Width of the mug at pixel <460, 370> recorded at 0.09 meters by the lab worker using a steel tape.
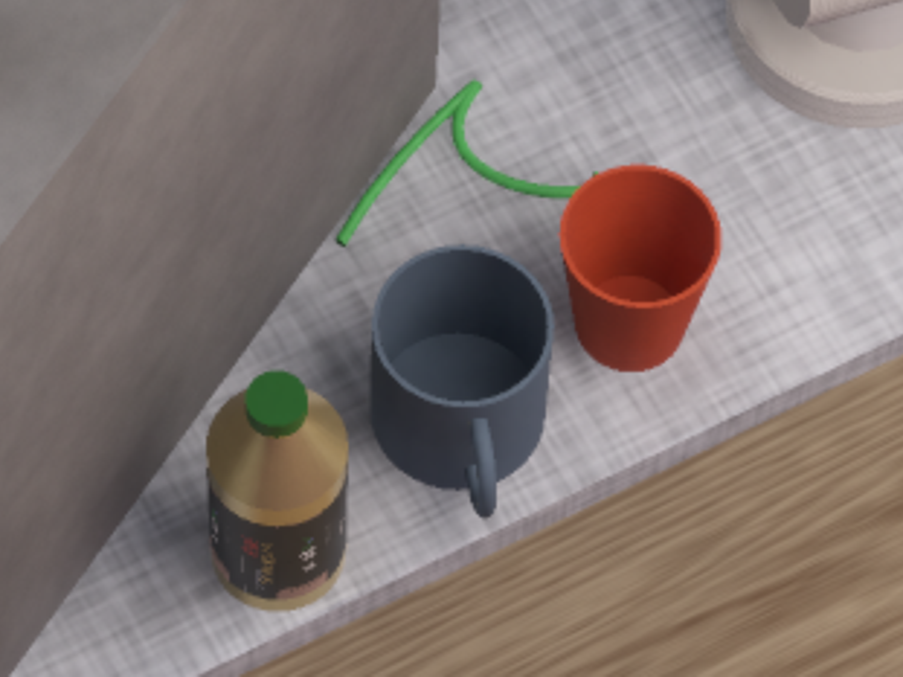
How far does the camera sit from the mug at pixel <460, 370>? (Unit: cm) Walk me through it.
Physical size: about 9.0 cm (your figure)
Opposite edges: (373, 371), (547, 387)
Size in pixels = sqrt((547 - 373)^2 + (387 - 371)^2) = 175 px
Focal length: about 4730 px
Distance = focal length * physical size / size in pixels = 4730 * 9.0 / 175 = 243.3 cm
